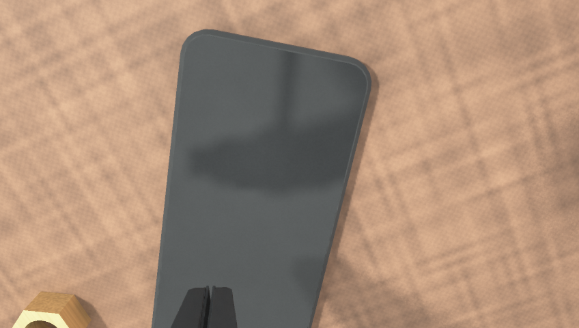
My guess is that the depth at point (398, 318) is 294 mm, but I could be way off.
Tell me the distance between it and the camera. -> 199 mm
